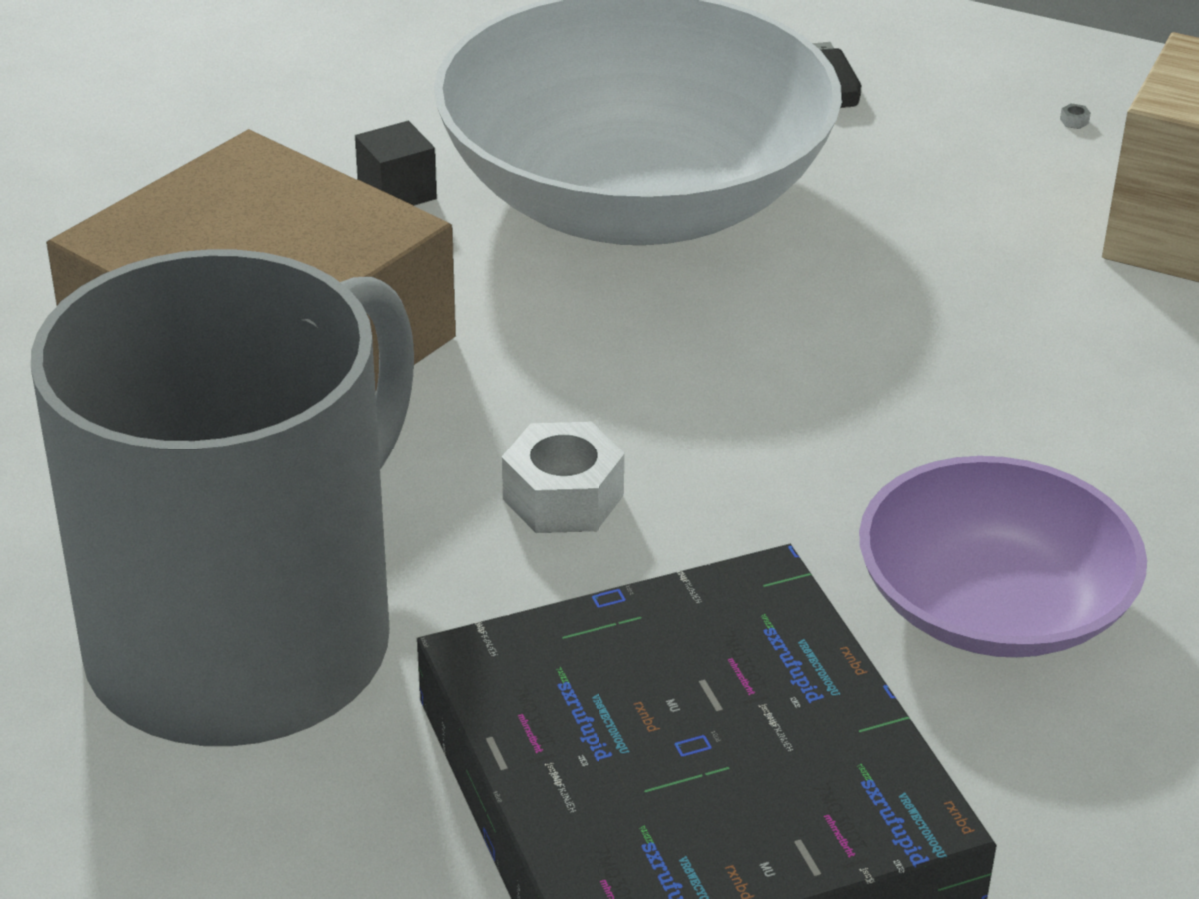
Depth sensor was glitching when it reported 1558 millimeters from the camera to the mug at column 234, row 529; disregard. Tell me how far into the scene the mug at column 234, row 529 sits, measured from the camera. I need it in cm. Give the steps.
True span: about 8.4 cm
Edges: (58, 525), (379, 469)
Apparent span = sqrt((379 - 58)^2 + (525 - 469)^2) = 326 px
Focal length: about 2330 px
Depth = focal length * true span / apparent span = 2330 * 8.4 / 326 = 60.0 cm
